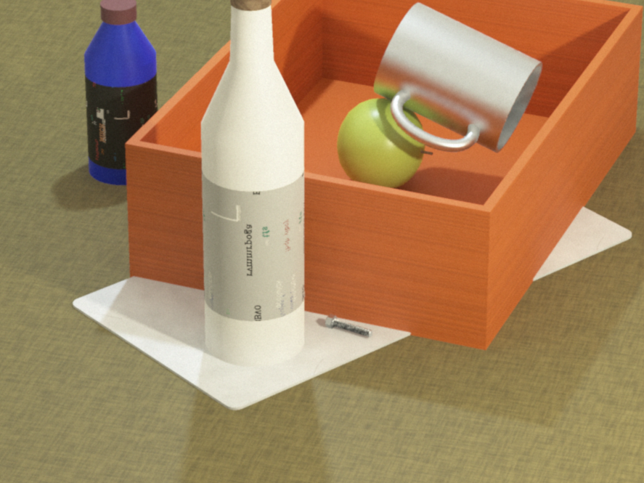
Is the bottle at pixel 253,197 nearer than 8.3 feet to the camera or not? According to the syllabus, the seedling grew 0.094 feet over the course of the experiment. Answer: yes
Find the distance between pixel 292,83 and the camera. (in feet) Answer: ~8.6 feet
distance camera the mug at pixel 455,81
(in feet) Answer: ~7.9 feet
